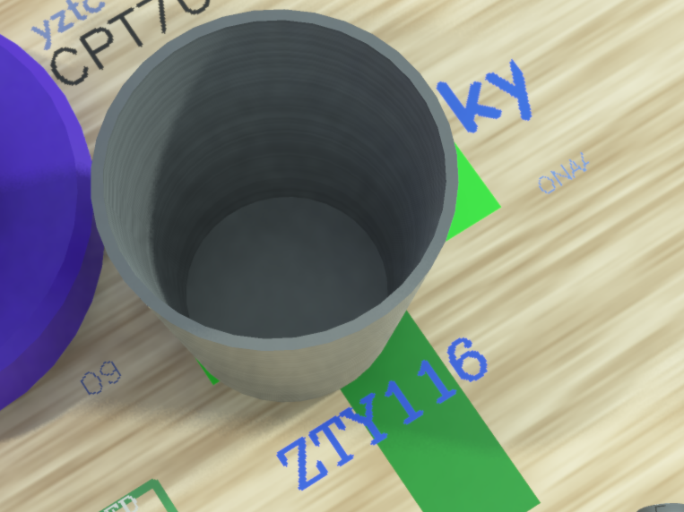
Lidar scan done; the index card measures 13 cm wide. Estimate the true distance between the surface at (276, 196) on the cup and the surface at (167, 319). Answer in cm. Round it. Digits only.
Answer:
11
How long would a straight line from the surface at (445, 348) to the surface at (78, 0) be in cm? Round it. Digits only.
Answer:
15
